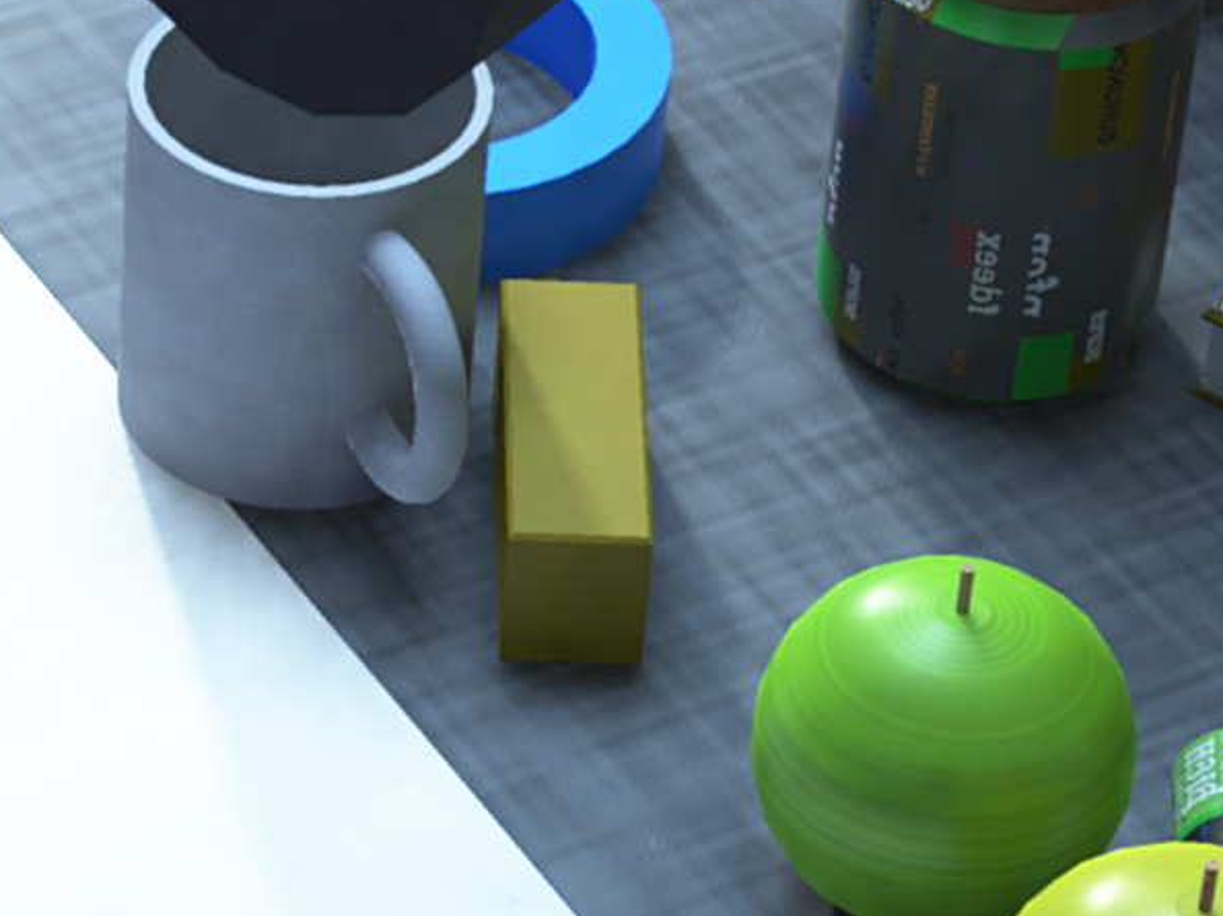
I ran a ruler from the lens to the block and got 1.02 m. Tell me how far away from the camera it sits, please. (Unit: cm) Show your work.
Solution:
Depth ≈ 102.0 cm, as given
There's nothing to calculate: the depth is 102.0 cm.
